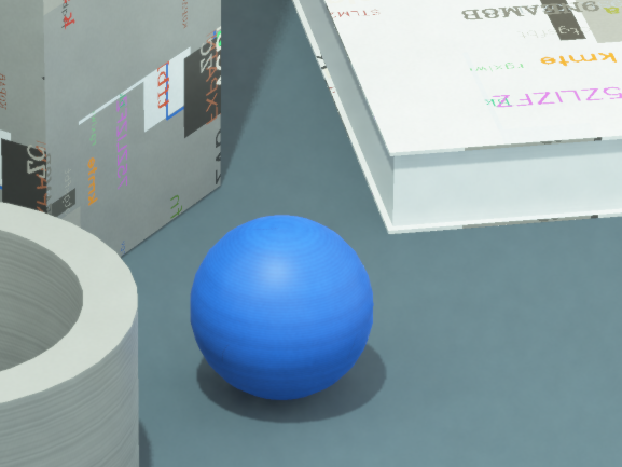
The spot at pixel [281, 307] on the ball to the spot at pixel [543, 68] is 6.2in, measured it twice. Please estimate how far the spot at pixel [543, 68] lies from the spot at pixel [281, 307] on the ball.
6.2in.
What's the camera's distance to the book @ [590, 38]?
50.1in.
